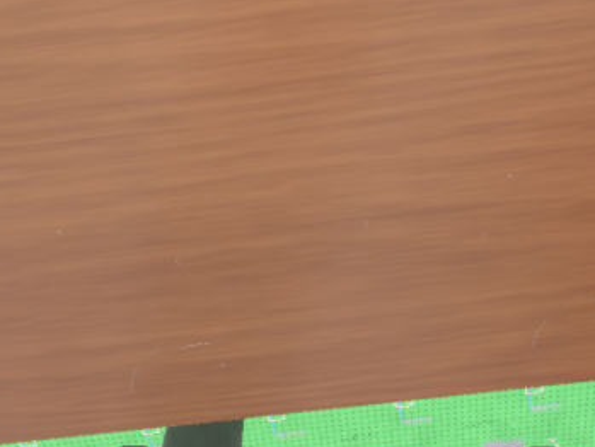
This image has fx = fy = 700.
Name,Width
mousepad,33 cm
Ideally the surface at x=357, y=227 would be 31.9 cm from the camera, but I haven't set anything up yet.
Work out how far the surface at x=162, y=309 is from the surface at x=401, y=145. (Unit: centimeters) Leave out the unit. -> 15.6
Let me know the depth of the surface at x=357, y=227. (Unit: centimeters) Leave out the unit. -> 36.4
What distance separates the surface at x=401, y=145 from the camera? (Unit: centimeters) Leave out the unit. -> 34.5
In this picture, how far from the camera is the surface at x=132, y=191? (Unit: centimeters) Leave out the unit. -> 35.3
